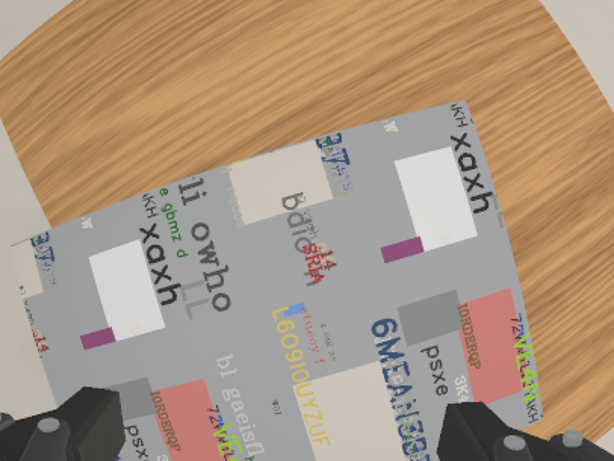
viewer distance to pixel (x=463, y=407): 9.6cm
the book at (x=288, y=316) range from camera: 16.8cm
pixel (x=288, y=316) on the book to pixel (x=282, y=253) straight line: 2.4cm
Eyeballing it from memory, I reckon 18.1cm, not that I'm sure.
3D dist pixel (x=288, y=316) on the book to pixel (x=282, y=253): 2.4cm
